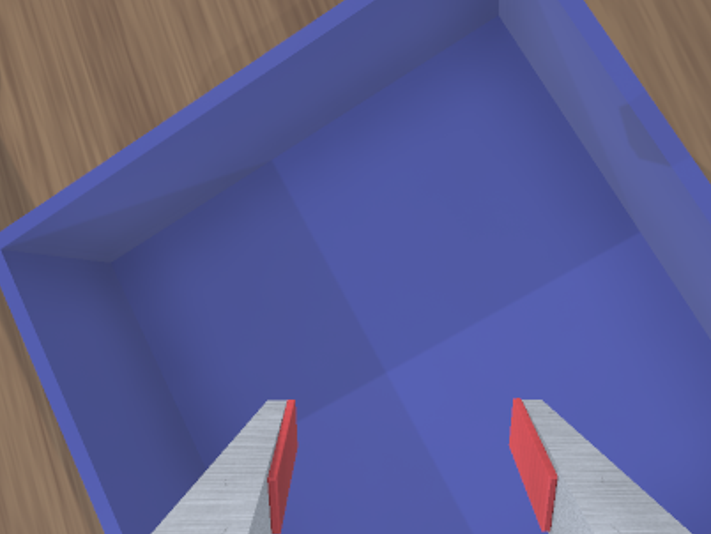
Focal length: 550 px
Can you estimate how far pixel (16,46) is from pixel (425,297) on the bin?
approx. 0.3 meters
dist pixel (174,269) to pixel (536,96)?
approx. 0.21 meters
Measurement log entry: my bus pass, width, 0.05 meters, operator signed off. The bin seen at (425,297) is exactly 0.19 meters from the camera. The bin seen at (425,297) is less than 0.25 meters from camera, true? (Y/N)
Y
